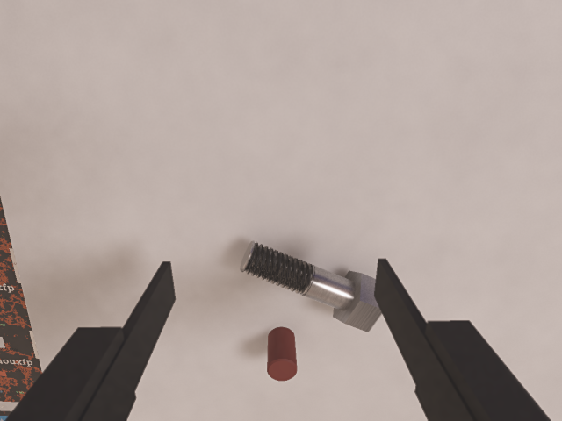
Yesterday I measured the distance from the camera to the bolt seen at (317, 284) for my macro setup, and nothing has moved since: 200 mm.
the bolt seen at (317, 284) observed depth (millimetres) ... 200
